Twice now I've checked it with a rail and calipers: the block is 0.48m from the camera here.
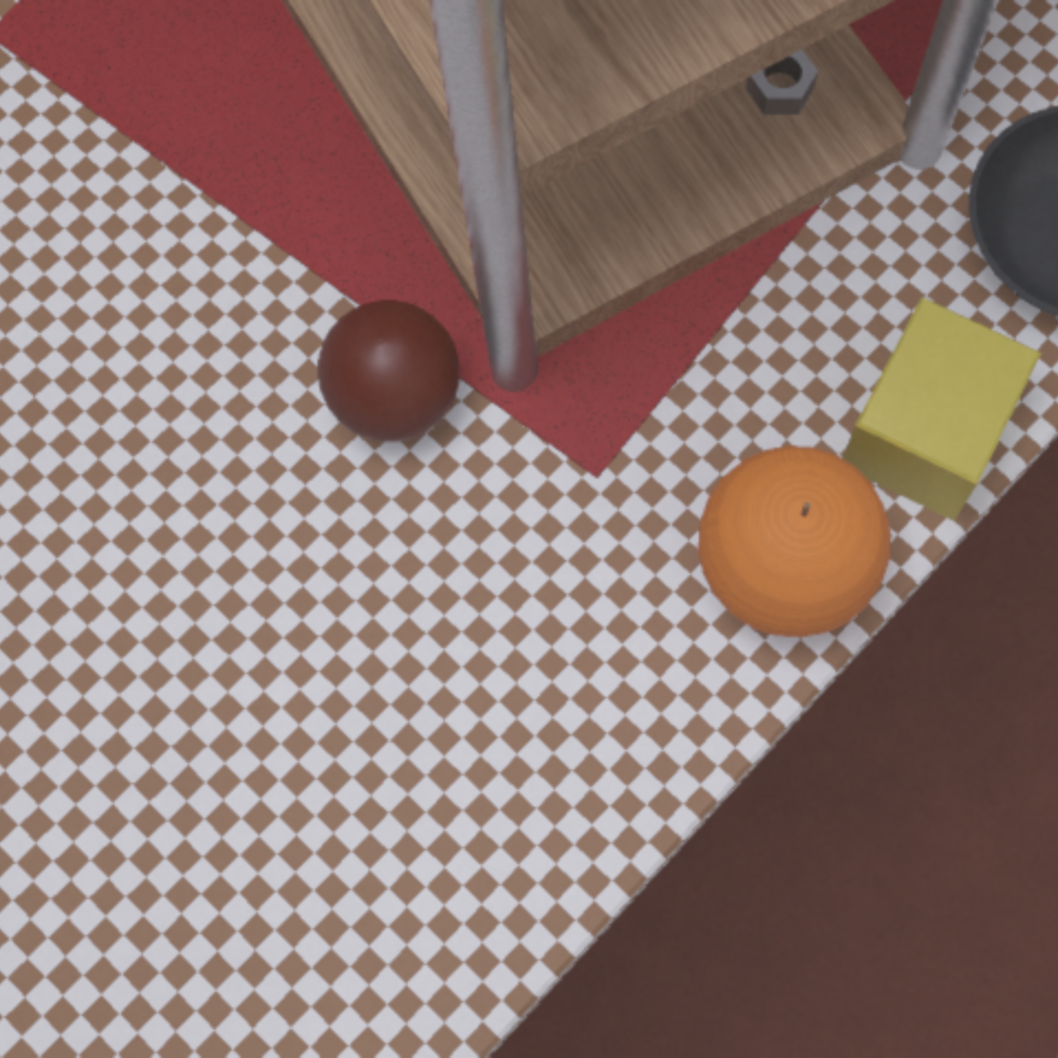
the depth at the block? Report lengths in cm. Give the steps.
Distance from the camera ~ 48.0 cm (as stated)
So the depth is 48.0 cm.
